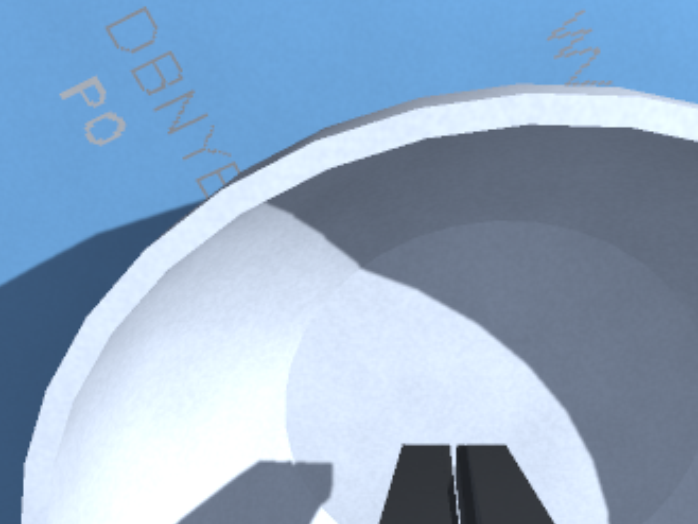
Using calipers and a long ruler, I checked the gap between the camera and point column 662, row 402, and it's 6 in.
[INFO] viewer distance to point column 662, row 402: 6 in
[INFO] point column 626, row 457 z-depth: 6 in
